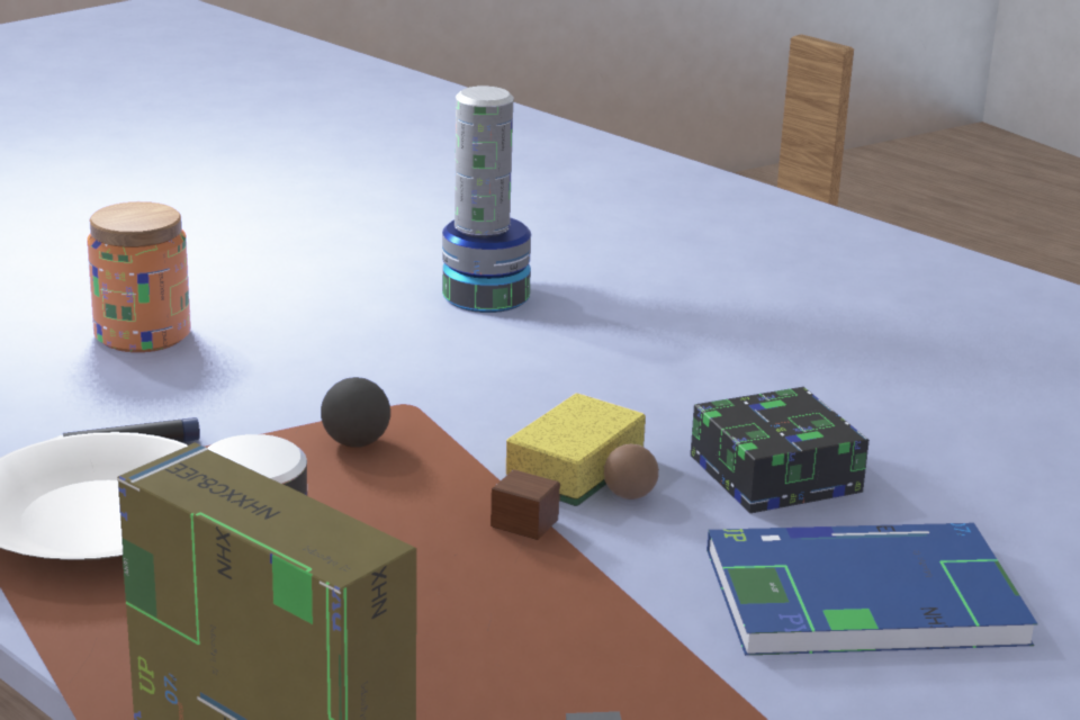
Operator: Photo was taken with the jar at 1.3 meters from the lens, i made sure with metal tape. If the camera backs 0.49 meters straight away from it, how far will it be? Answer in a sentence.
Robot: That comes to 1.79 meters.
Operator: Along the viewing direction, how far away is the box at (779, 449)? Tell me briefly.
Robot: 1.14 meters.
